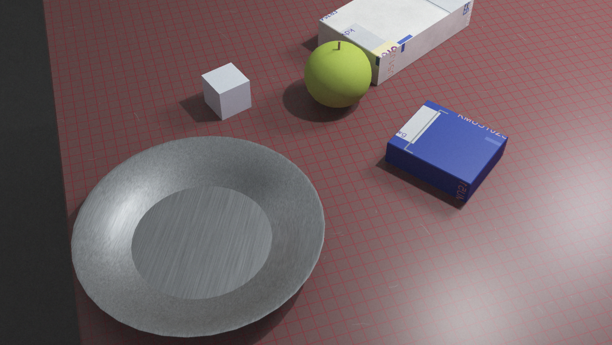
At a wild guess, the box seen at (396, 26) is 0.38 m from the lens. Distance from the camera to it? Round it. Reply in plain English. The range from the camera to the box seen at (396, 26) is 0.77 m.
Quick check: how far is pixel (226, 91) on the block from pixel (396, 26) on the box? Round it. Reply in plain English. The straight-line distance between pixel (226, 91) on the block and pixel (396, 26) on the box is 0.21 m.
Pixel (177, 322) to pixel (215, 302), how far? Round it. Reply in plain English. The vector from pixel (177, 322) to pixel (215, 302) has a length of 0.04 m.
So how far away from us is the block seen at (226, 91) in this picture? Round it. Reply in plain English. Relative to the camera, the block seen at (226, 91) sits at a depth of 0.7 m.
